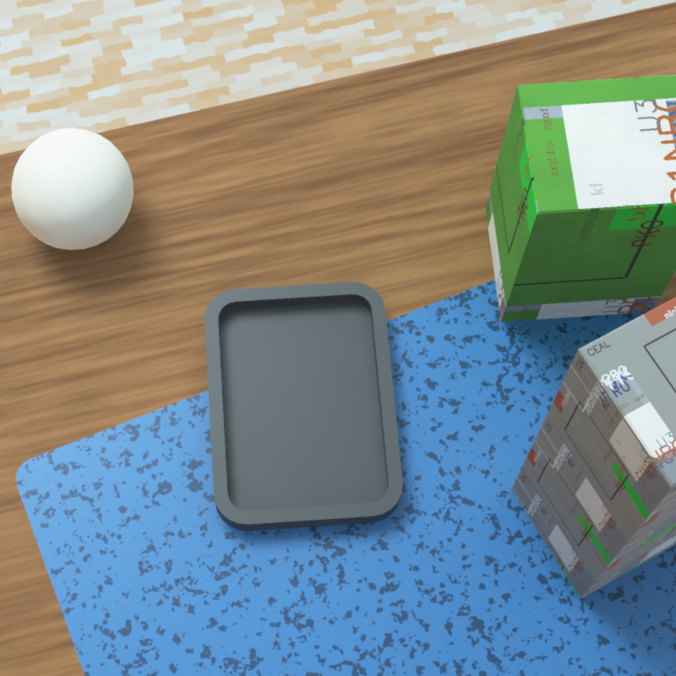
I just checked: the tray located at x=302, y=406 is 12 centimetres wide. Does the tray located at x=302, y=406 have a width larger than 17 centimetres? no
